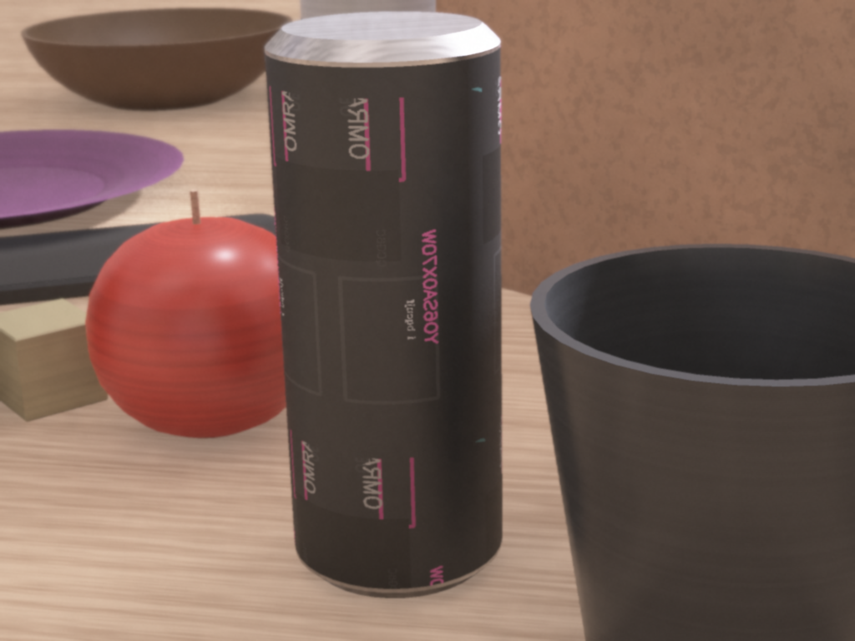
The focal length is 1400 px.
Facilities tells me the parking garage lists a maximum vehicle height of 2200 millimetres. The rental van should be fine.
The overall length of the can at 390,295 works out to 138 millimetres.
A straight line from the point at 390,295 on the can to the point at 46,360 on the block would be 175 millimetres long.
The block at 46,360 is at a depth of 441 millimetres.
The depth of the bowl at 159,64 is 861 millimetres.
